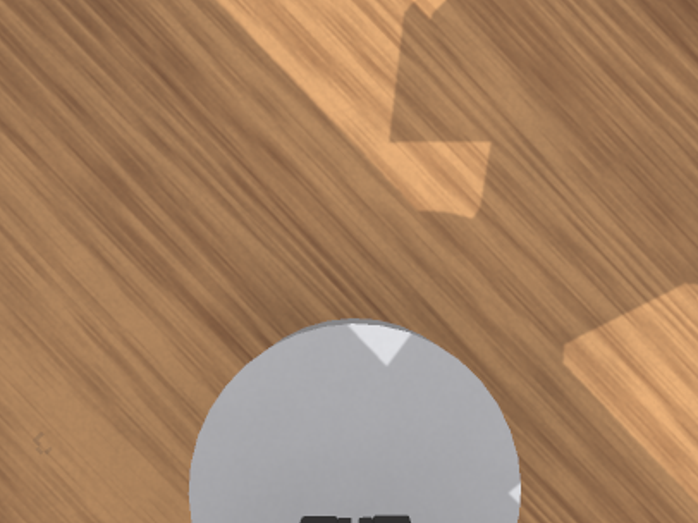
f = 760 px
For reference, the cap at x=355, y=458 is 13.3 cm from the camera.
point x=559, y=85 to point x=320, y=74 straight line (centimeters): 5.1
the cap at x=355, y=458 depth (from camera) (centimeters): 13.3
